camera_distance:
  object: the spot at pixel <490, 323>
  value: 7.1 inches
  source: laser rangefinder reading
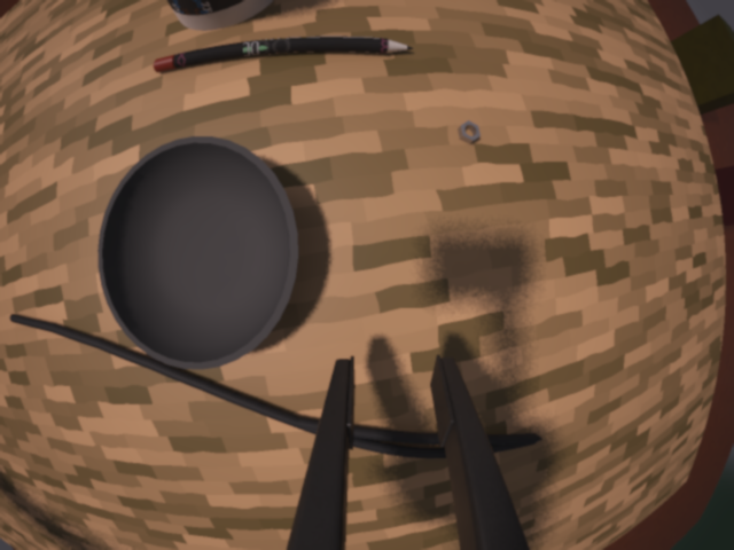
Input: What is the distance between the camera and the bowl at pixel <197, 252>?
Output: 6.2 inches
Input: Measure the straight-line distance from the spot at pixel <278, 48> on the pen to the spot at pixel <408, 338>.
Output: 7.6 inches
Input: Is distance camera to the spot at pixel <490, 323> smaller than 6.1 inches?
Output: no
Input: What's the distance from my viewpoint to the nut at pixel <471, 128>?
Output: 6.7 inches
